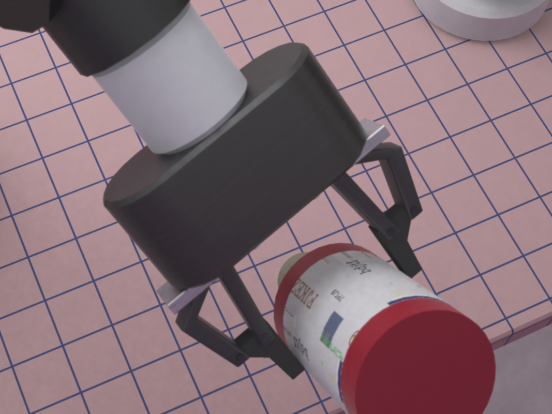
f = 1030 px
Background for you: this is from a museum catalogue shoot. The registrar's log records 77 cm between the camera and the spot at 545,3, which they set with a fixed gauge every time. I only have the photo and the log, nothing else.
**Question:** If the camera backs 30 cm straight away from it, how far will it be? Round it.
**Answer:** 107 cm

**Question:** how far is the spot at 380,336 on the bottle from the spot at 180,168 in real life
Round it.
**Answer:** 11 cm

